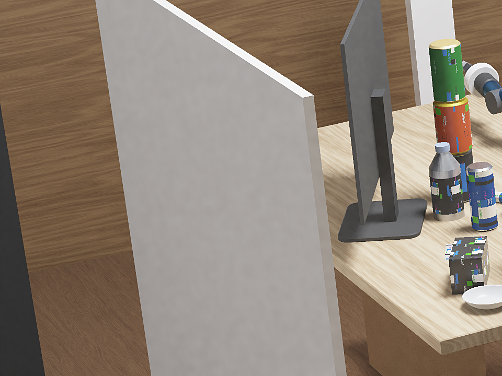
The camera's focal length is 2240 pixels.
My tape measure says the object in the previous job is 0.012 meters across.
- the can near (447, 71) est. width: 0.06 meters
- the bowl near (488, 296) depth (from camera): 4.17 meters
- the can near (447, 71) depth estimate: 4.6 meters
